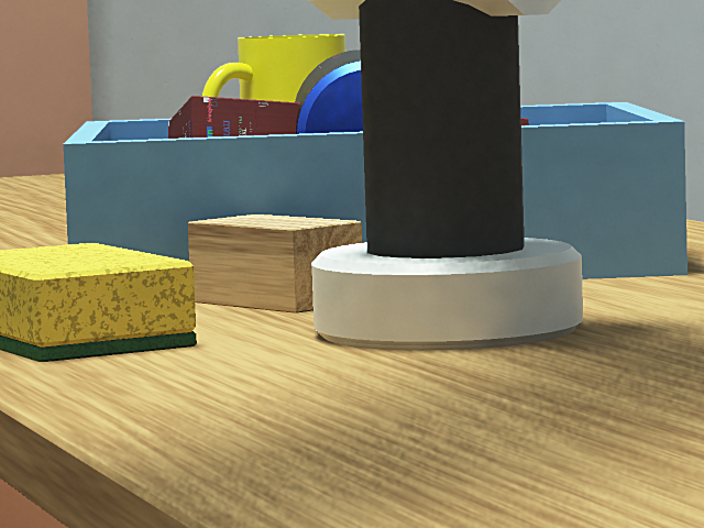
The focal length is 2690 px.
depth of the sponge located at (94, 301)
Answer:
That's 1.093 m.
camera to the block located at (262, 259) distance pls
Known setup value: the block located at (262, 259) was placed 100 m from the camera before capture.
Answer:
It looks closer to 1.227 m, so I'd double-check that 100 m.
